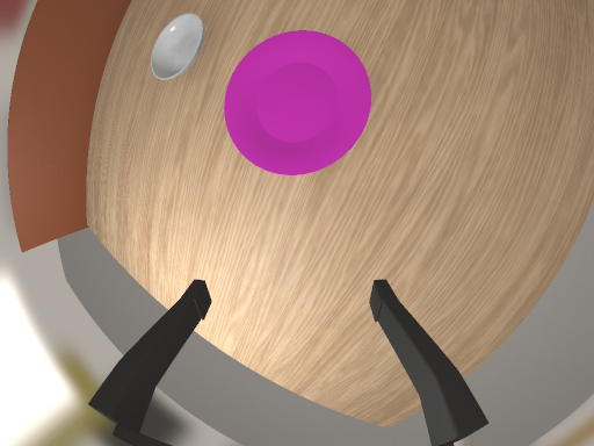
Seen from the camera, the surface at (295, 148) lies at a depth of 0.298 meters.
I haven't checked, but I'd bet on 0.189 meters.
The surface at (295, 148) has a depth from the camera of 0.298 meters.
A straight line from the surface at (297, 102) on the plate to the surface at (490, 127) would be 0.261 meters long.
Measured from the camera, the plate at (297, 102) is 0.283 meters away.
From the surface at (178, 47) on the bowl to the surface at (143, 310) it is 2.617 meters.
